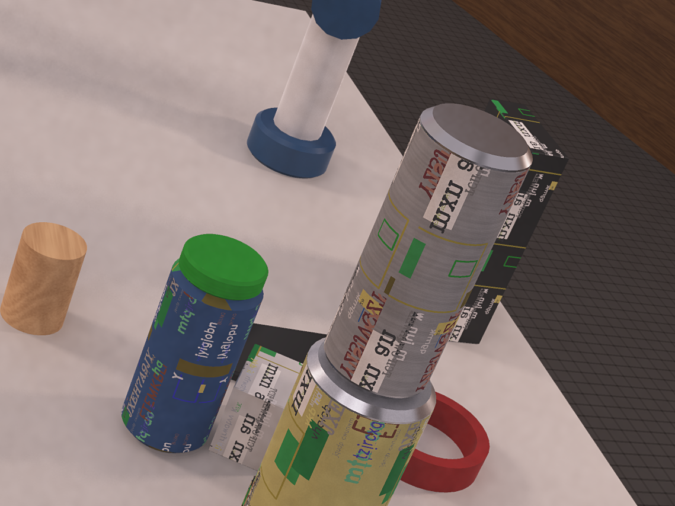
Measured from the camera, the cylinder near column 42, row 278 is 42.9 inches away.
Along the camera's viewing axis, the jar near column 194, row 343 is 39.4 inches out.
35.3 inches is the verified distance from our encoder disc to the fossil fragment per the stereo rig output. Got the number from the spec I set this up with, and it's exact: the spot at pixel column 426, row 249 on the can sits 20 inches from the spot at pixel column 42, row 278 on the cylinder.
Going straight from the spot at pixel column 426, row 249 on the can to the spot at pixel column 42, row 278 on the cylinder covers 20 inches.
